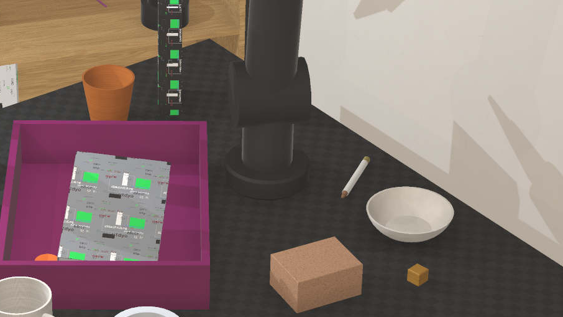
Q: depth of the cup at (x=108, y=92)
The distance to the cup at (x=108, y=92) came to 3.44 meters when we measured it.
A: 3.44 meters.
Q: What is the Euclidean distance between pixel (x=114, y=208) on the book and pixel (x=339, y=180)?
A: 0.42 meters.
